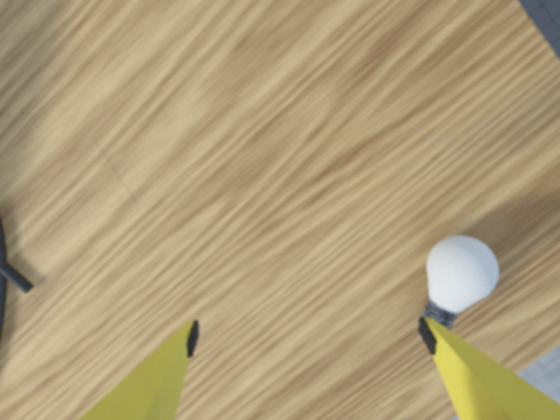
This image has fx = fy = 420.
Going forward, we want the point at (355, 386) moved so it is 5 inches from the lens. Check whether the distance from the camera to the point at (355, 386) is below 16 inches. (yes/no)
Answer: yes
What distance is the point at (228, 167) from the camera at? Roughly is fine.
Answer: It's 9 inches away.
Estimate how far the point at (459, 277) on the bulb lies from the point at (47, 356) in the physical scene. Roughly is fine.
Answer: Straight line: 9 inches.
